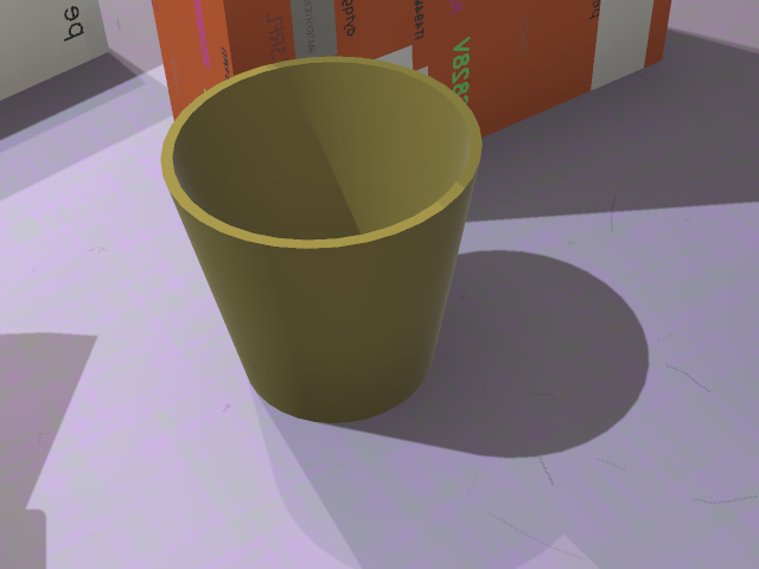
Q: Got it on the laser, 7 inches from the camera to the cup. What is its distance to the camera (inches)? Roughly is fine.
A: 7 inches
